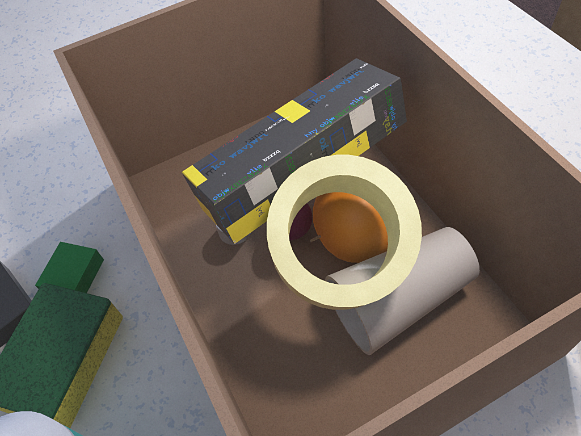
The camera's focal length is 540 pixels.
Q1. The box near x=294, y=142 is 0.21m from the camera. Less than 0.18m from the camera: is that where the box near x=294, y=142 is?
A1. no

